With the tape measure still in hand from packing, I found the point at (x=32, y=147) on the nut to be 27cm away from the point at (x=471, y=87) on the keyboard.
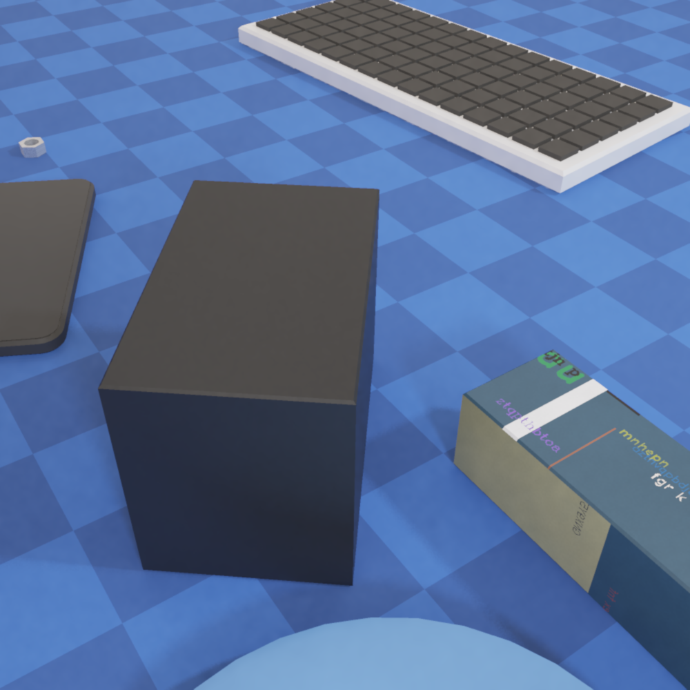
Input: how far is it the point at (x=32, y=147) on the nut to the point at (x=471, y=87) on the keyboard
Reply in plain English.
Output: Between the point at (x=32, y=147) on the nut and the point at (x=471, y=87) on the keyboard, the distance is 27cm.
